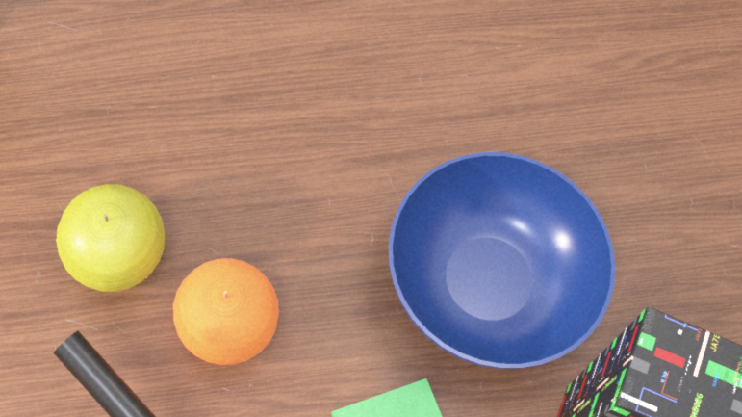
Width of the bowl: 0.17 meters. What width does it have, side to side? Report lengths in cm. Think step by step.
Physical size: about 17.0 cm (as stated)
Answer: 17.0 cm
